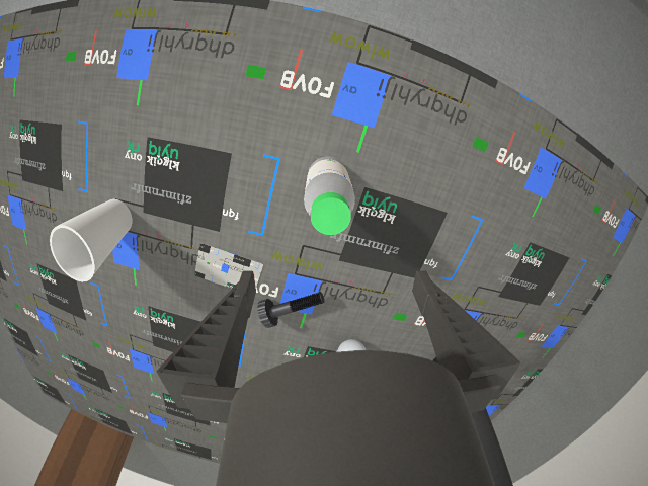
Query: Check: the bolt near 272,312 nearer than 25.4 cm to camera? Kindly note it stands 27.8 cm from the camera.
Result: No
